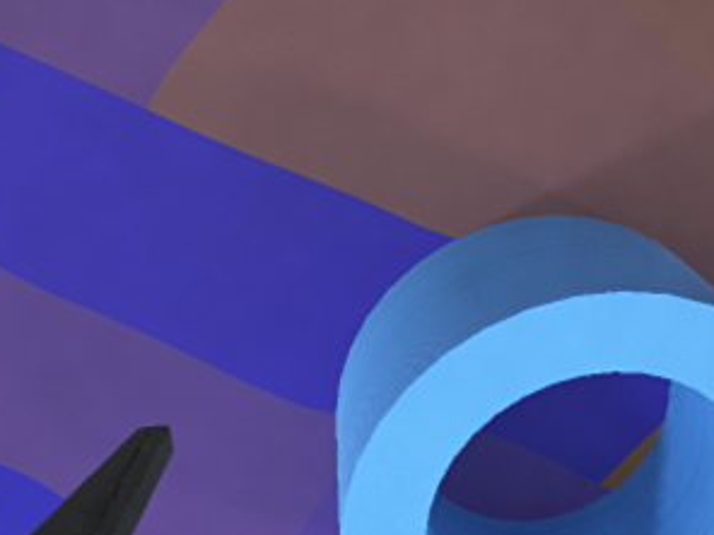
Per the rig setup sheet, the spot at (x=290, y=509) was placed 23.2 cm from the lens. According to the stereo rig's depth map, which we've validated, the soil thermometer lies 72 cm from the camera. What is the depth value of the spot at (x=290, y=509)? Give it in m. 0.232 meters
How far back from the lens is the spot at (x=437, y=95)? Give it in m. about 0.189 meters
